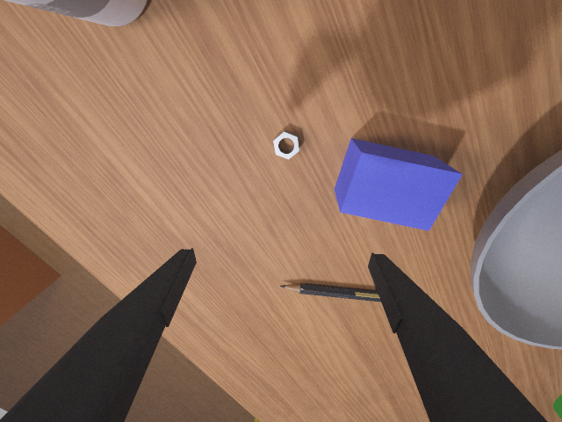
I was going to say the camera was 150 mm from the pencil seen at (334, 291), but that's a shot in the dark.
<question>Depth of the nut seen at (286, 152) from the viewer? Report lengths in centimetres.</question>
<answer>Approx. 17 centimetres</answer>
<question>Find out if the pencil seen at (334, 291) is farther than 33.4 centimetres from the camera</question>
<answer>Nope</answer>
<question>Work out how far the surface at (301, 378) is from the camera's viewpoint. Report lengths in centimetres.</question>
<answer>Approx. 31.4 centimetres</answer>
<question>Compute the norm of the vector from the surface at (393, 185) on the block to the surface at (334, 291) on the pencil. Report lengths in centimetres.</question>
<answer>Approx. 12.1 centimetres</answer>
